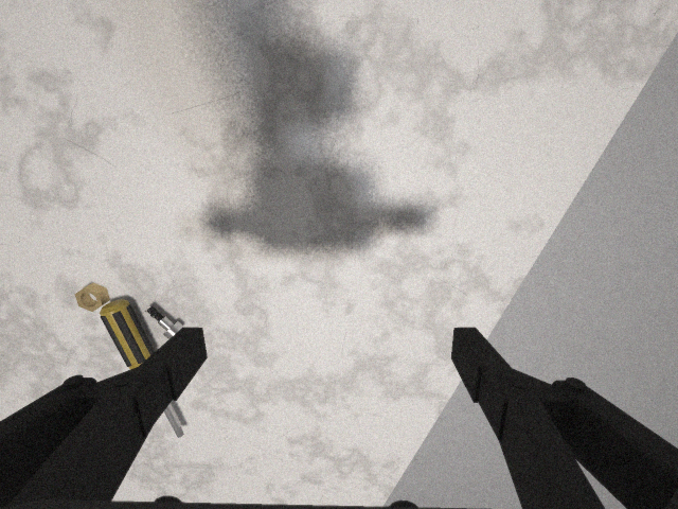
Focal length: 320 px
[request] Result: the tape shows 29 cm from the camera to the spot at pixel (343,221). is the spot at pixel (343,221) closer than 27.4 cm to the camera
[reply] no
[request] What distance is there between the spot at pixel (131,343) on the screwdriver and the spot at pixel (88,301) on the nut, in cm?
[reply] 5.9
